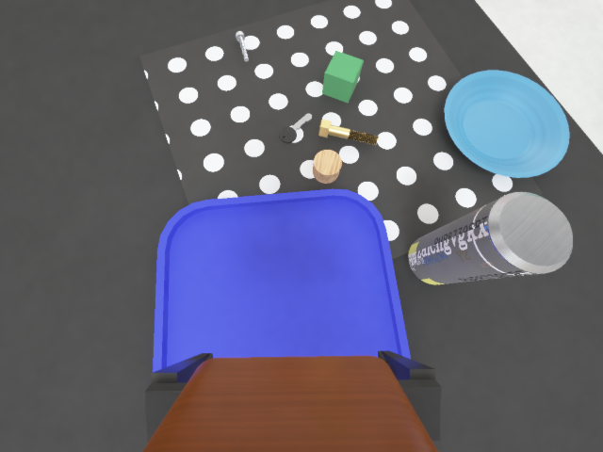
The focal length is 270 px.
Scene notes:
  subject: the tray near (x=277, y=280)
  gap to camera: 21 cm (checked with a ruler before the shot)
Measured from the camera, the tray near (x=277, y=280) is 21 cm away.
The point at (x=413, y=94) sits 26.1 cm from the camera.
